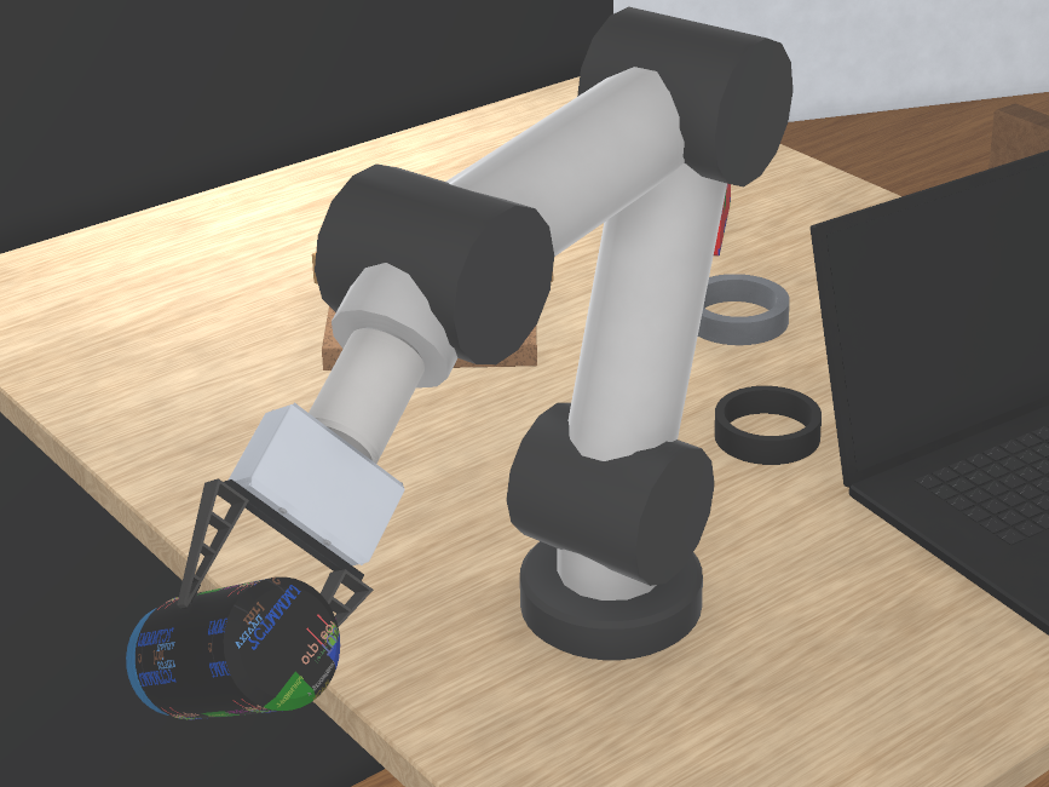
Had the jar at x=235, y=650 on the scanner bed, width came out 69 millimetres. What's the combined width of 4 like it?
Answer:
276 millimetres
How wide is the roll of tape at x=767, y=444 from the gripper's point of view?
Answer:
89 millimetres
